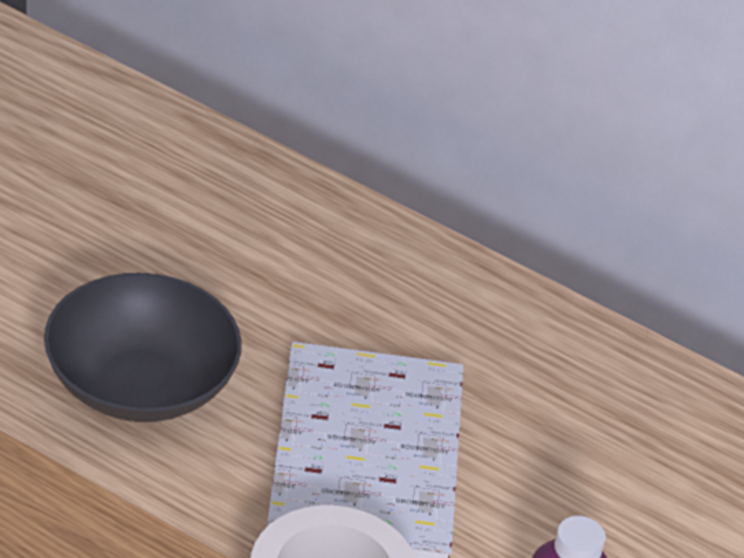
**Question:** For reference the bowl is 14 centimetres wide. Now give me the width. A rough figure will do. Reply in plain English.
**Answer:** The true width of the bowl is 14 centimetres.

